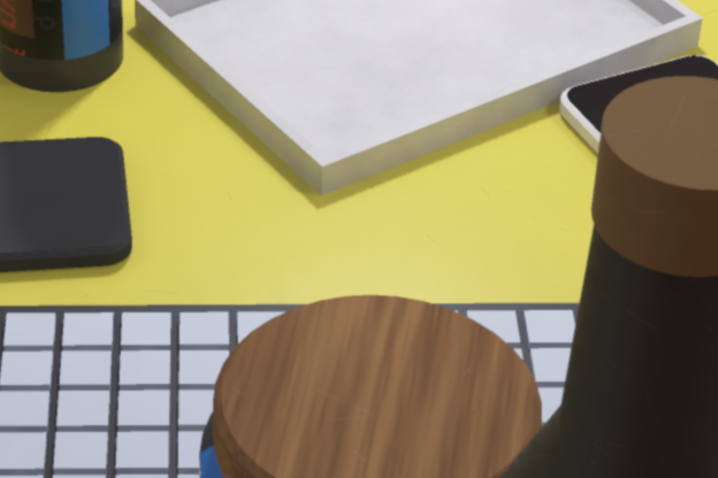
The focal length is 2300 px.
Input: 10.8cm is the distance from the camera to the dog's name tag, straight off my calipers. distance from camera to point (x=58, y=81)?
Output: about 87.8cm
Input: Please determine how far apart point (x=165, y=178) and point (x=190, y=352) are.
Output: about 11.7cm
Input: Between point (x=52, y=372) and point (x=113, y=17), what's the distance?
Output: about 19.1cm
